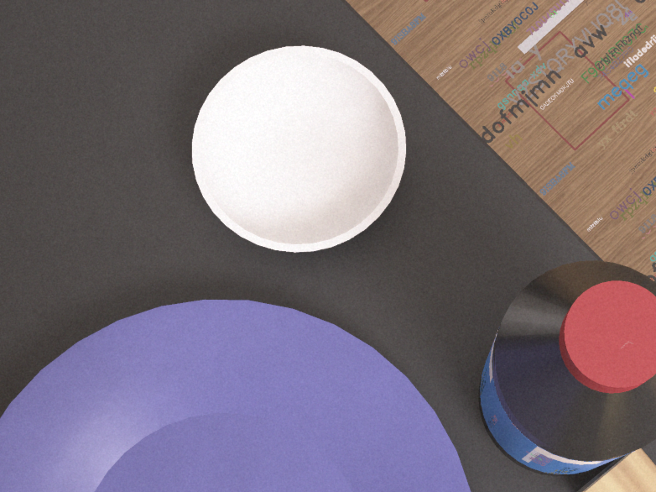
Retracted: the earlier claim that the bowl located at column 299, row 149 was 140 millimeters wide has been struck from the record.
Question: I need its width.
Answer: 82 millimeters.

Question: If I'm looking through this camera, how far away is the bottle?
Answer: 348 millimeters.

